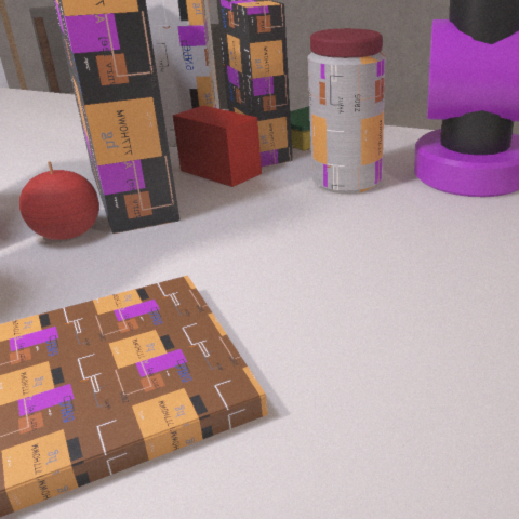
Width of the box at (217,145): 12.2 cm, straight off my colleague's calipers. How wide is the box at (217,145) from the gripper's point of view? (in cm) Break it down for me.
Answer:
Real size = 12.2 cm (as stated)
There's nothing to calculate: the width is 12.2 cm.
